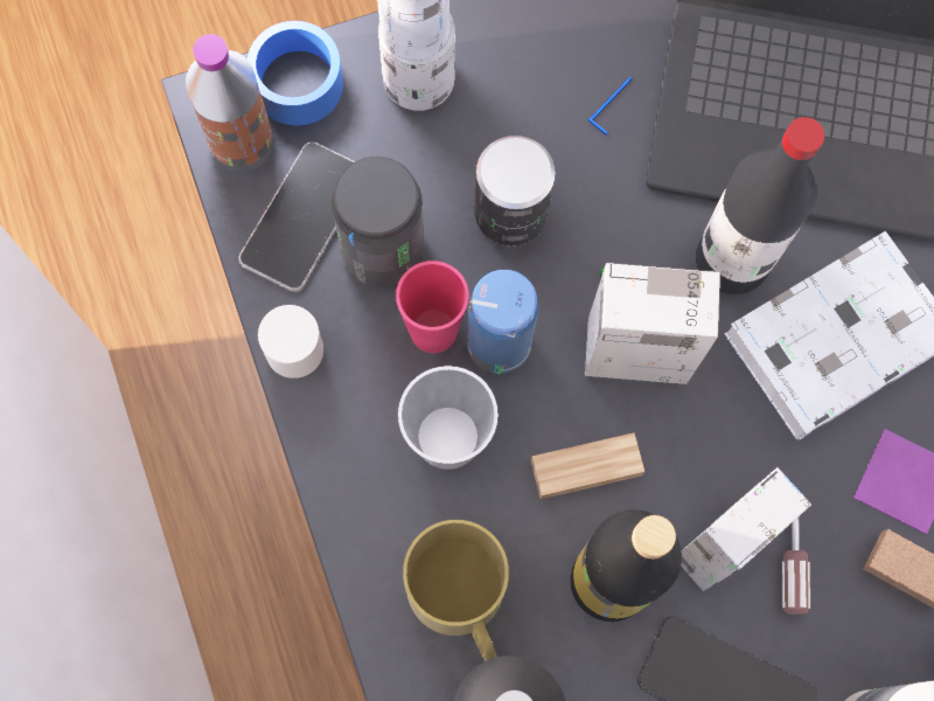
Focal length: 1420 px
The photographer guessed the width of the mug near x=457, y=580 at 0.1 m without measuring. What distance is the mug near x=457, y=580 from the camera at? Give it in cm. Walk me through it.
Physical size ≈ 9.4 cm
Edges: (404, 579), (504, 595)
Size in the image = √((504 - 404)² + (595 - 579)²) = 101 px
Depth = focal length · physical size / size in the image = 1420 · 9.4 / 101 = 132.2 cm
